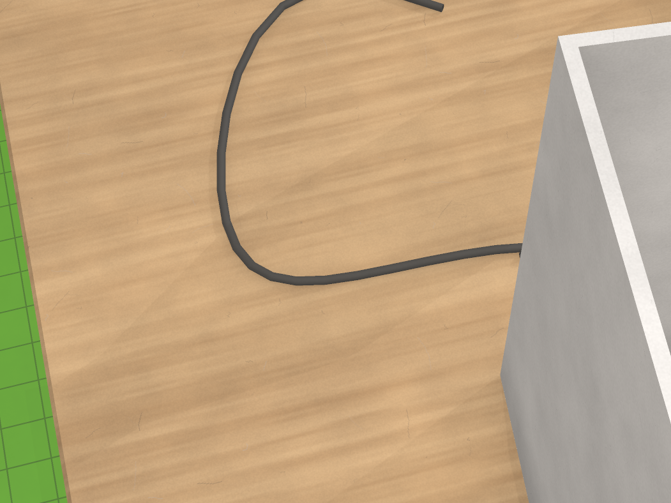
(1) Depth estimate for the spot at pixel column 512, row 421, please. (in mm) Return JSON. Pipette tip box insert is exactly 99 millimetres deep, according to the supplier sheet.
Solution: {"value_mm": 563}
